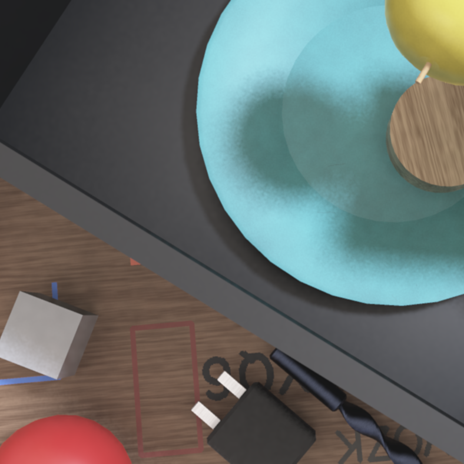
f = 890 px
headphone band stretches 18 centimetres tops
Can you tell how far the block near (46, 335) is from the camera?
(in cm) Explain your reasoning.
True size ≈ 4.6 cm
Edge pixels: (7, 320), (84, 350)
Size in the image = √((84 − 7)² + (350 − 320)²) = 83 px
Distance = focal length × true size ÷ size in the image = 890 × 4.6 ÷ 83 = 49.3 cm
